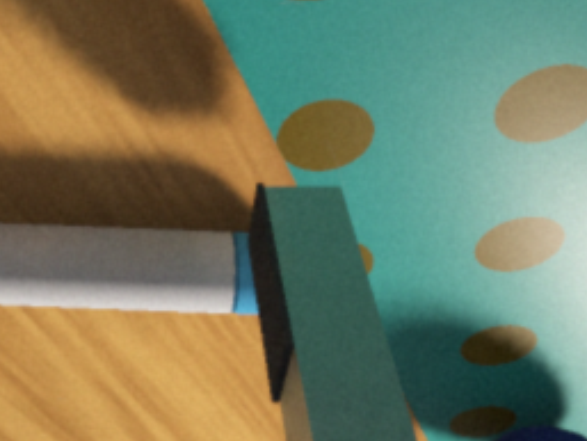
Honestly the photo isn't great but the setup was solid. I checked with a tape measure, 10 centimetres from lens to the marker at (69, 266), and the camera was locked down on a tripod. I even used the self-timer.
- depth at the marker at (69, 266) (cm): 10
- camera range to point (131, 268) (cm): 10.2
